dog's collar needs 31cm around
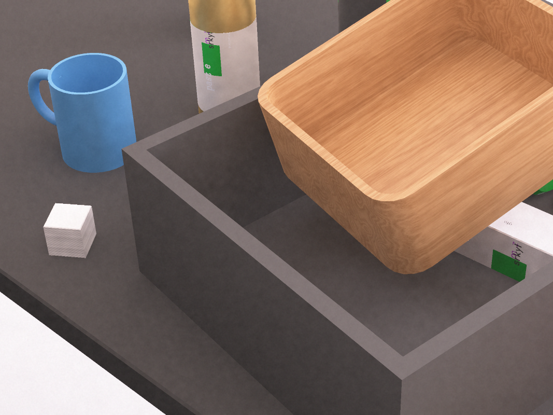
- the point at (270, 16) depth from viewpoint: 123cm.
